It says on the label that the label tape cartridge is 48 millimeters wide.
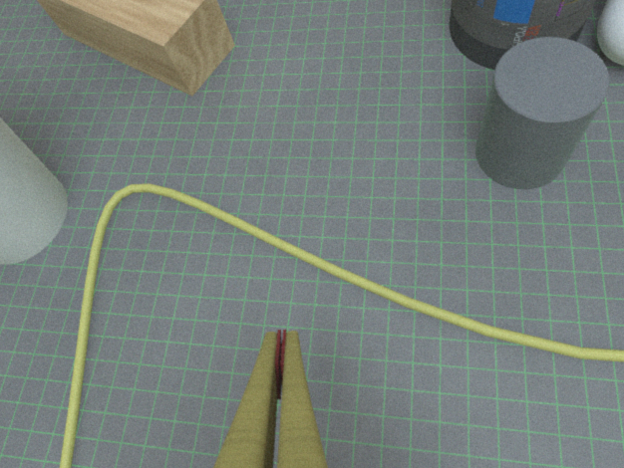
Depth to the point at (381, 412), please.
The range from the camera to the point at (381, 412) is 189 millimeters.

